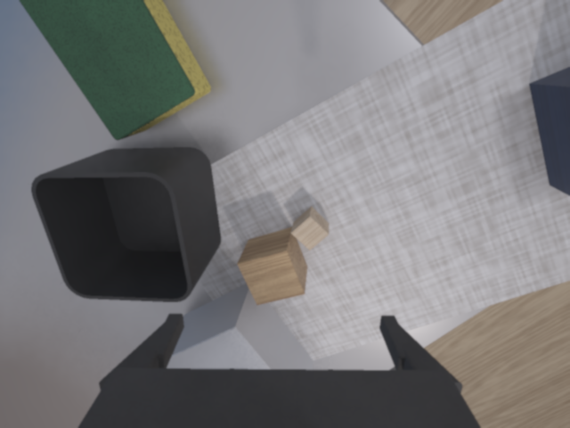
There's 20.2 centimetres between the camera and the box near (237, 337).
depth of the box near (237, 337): 20.2 centimetres.
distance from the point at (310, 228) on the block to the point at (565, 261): 16.1 centimetres.
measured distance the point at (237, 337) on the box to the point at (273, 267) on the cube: 4.9 centimetres.
